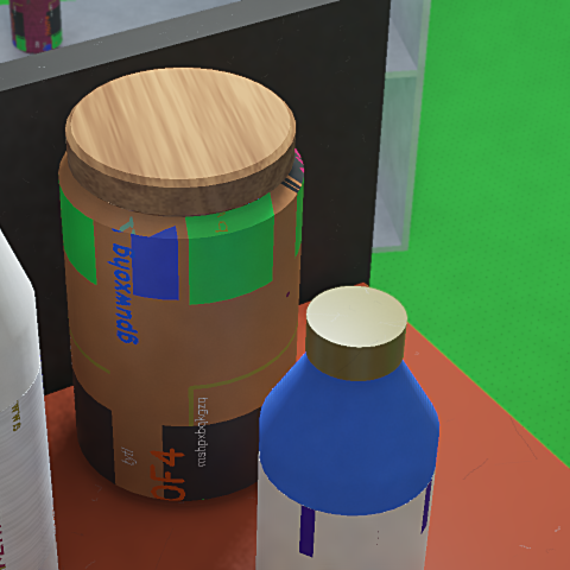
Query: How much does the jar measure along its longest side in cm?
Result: 16.2
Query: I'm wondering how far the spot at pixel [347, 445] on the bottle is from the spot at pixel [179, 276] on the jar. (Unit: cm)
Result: 9.4
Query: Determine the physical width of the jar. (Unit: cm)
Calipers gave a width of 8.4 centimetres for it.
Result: 8.4
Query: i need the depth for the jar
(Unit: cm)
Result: 52.1
